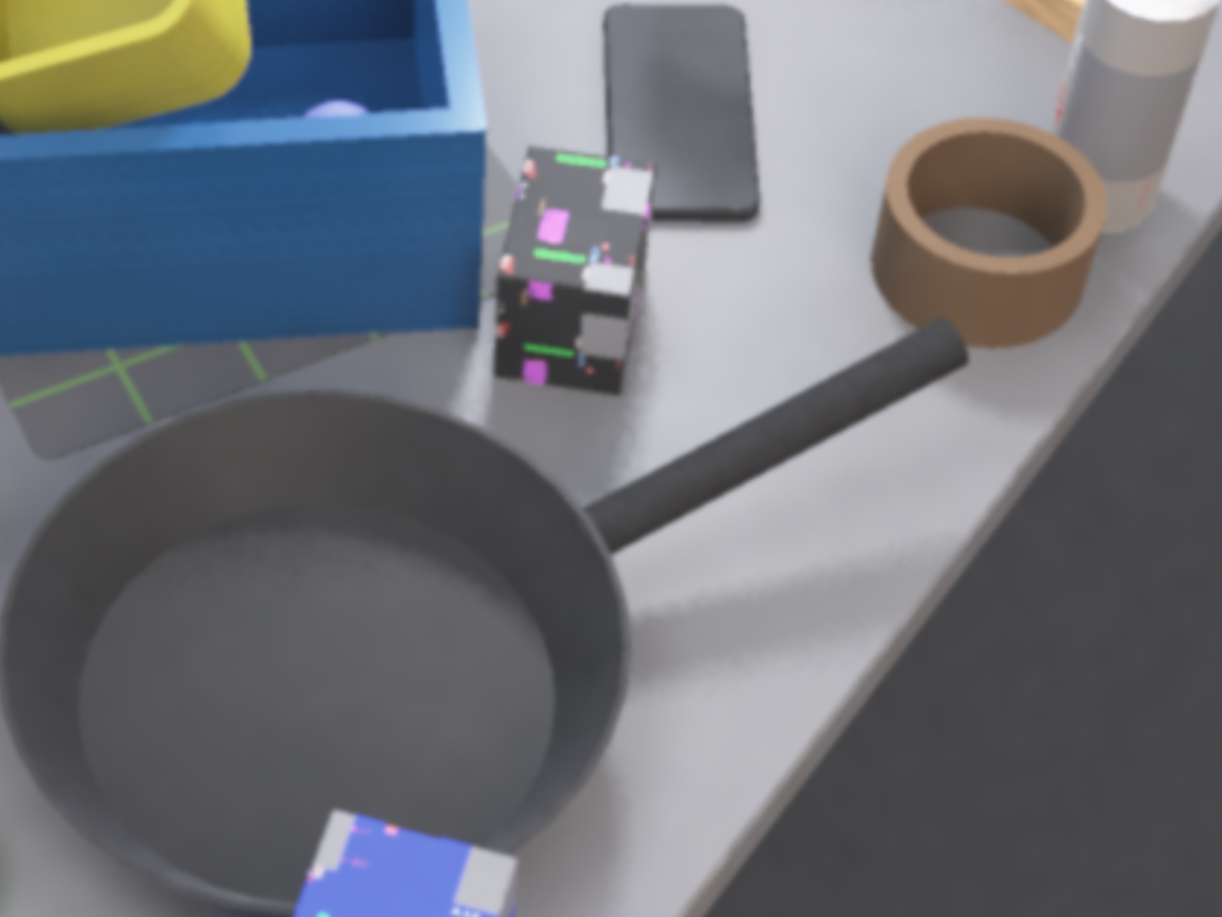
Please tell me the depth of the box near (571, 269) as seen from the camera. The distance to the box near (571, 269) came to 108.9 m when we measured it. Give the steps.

108.9 m can't be right, so I'll go by the picture.
True size ≈ 9.9 cm
Edges: (554, 386), (588, 156)
Size in pixels = √((588 − 554)² + (386 − 156)²) = 232 px
Focal length ≈ 2560 px
Distance = focal length × true size ÷ size in pixels = 2560 × 9.9 ÷ 232 = 109.2 cm
